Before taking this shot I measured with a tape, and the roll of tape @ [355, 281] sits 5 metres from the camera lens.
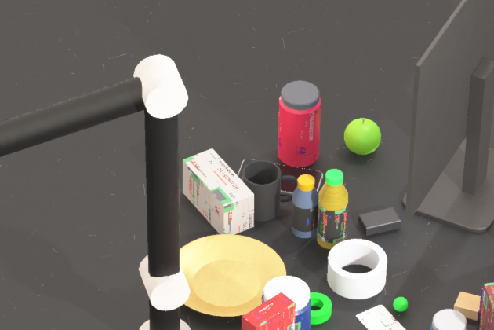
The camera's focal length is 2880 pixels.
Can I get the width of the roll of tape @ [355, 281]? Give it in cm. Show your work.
Depth ≈ 500.0 cm (given)
Edge pixels: (328, 269), (386, 269)
Size in the image = 386 - 328 = 58 px
Actual size = depth * size in the image / focal length = 500.0 * 58 / 2880 = 10.1 cm
